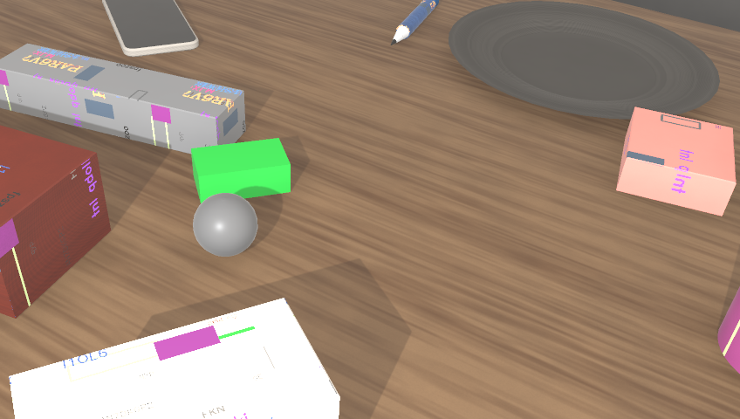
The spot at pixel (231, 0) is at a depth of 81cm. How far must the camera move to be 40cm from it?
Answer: It works out to 41cm.
